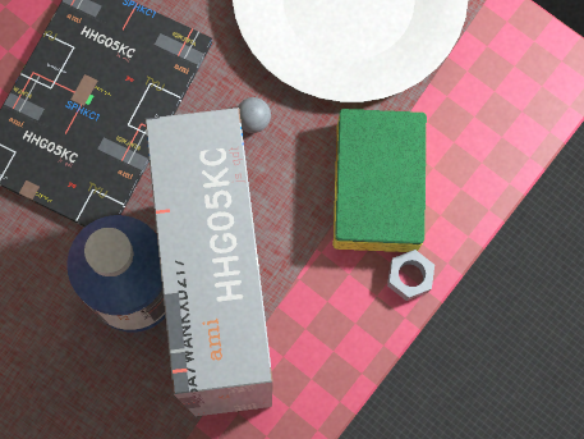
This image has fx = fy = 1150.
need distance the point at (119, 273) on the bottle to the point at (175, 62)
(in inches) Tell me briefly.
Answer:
Around 9.1 inches, point to point.
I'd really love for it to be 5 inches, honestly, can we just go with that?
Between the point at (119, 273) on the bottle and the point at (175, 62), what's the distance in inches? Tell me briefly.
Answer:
9.1 inches
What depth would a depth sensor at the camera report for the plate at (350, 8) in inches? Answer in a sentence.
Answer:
That's 36.6 inches.
